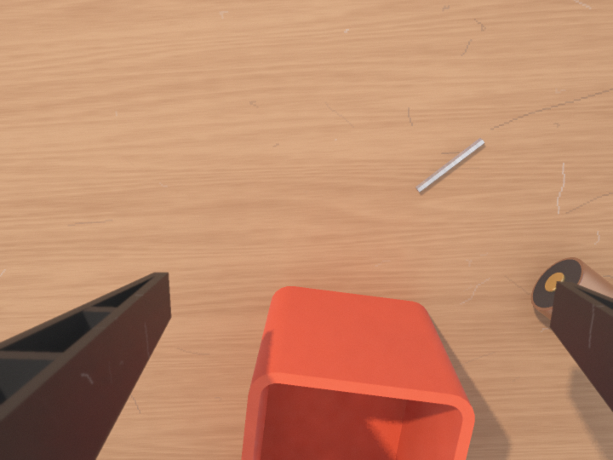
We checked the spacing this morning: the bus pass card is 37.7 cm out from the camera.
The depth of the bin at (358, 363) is 17 cm.
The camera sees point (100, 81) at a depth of 20.8 cm.
